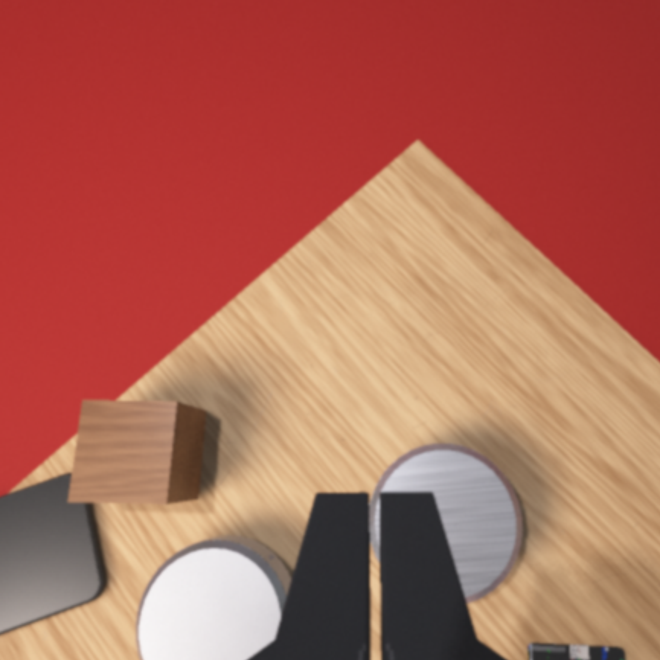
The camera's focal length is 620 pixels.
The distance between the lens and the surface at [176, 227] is 0.44 metres.
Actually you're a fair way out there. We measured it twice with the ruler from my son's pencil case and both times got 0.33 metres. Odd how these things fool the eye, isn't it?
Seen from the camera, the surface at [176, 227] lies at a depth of 0.33 metres.
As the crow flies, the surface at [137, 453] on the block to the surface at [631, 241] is 0.25 metres.
